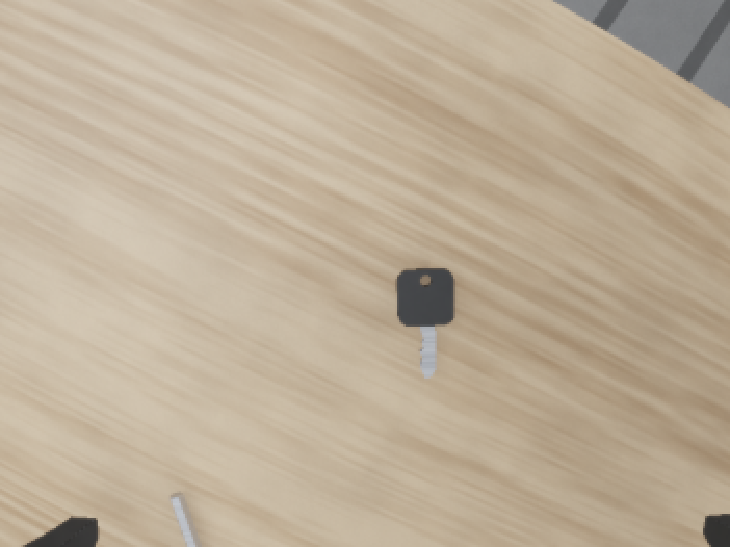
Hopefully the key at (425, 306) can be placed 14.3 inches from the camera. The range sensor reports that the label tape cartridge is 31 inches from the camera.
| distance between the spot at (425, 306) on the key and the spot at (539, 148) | 2.7 inches. |
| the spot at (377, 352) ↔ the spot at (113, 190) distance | 4.4 inches. |
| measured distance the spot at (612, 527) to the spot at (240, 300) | 6.8 inches. |
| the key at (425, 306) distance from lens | 11.2 inches. |
